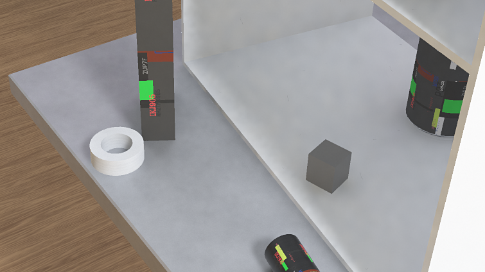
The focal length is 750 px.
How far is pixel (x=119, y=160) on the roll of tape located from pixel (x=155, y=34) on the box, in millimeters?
129mm
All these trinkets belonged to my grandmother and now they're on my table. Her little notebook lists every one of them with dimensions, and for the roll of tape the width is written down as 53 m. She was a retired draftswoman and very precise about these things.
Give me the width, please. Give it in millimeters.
Roughly 53mm. The 53 m figure must have the wrong number or unit.
